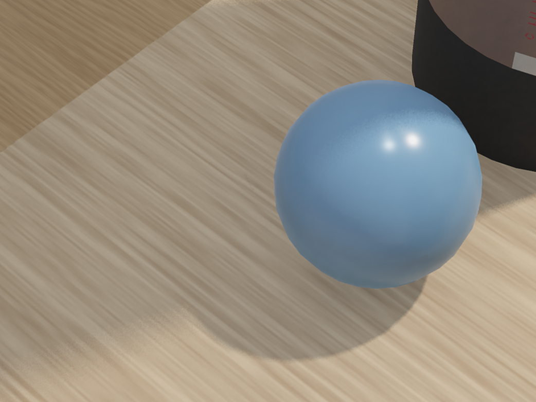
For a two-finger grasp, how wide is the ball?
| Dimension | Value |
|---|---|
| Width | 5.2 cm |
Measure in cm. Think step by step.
Actual span ≈ 5.2 cm (your figure)
So the width is 5.2 cm.
